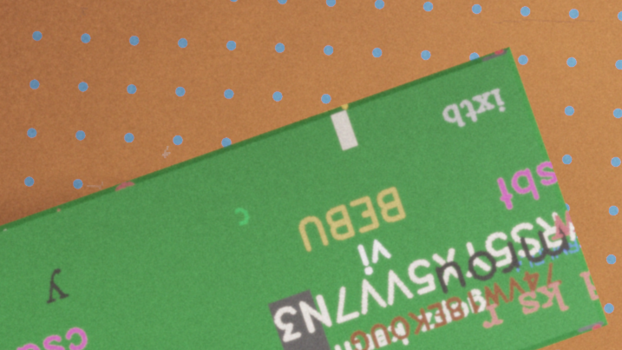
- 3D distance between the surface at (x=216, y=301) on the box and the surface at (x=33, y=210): 0.17 m.
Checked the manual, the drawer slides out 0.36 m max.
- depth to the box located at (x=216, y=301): 0.39 m.
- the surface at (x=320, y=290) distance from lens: 0.39 m.
